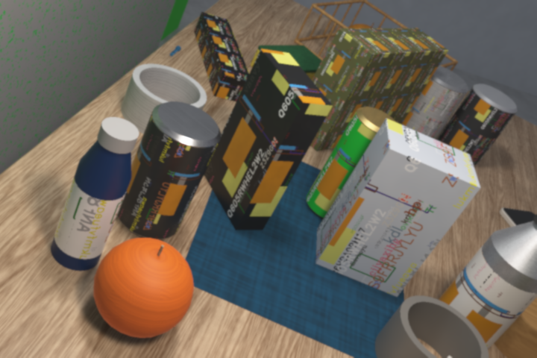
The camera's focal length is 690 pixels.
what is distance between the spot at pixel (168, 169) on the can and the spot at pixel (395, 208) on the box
Roughly 233 mm.
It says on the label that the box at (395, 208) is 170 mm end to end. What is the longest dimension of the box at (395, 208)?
170 mm.
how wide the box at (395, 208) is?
Roughly 112 mm.
